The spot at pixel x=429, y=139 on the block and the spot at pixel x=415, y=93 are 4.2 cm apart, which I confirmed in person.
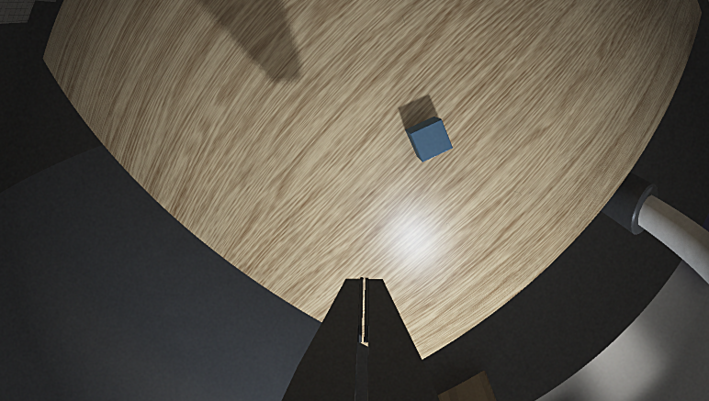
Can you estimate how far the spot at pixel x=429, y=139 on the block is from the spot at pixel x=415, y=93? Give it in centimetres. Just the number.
4.2
